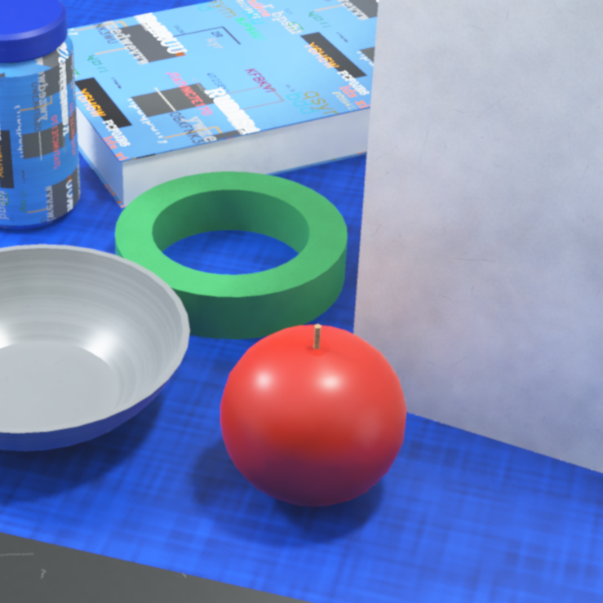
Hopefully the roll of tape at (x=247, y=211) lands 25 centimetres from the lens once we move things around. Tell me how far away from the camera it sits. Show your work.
Actual span ≈ 10.8 cm
Edges: (116, 255), (345, 255)
Span in the image = 345 − 116 = 229 px
Focal length ≈ 1600 px
Distance from the camera = focal length × actual span ÷ span in the image = 1600 × 10.8 ÷ 229 = 75.5 cm
